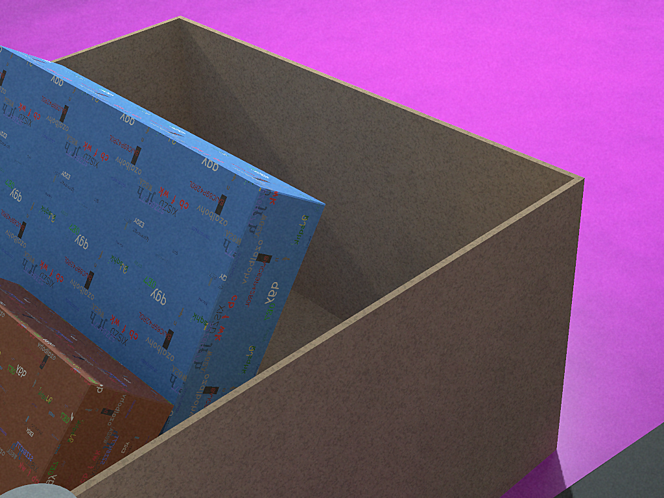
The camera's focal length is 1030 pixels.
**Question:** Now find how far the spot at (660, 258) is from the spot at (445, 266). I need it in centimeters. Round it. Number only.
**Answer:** 44

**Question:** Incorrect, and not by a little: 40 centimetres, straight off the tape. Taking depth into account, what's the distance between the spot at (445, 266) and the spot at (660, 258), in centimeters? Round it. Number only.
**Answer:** 40

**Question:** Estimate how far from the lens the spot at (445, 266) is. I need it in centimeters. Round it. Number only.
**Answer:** 49

